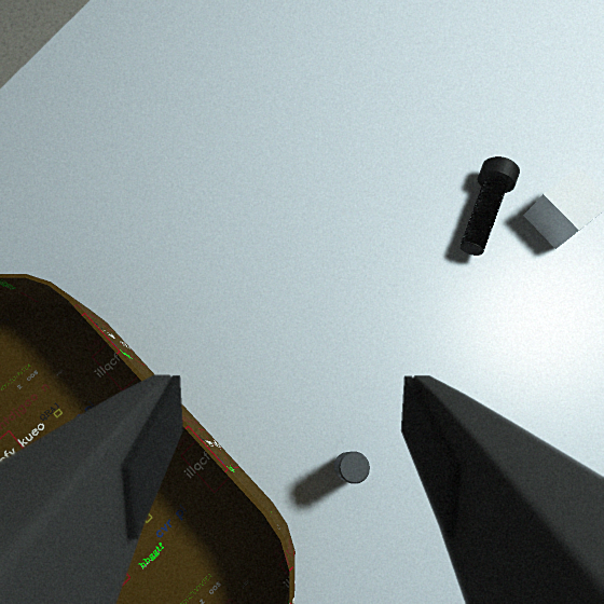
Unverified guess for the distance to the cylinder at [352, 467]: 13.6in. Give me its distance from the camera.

Approximately 11in

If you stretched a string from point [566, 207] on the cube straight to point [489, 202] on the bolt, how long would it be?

Approximately 1.8in

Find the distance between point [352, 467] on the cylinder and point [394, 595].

Approximately 3.3in

